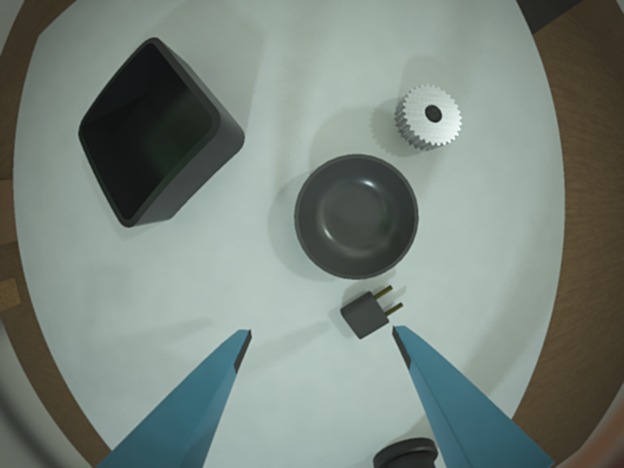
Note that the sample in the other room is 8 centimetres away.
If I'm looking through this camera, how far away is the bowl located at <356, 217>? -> 18.7 centimetres
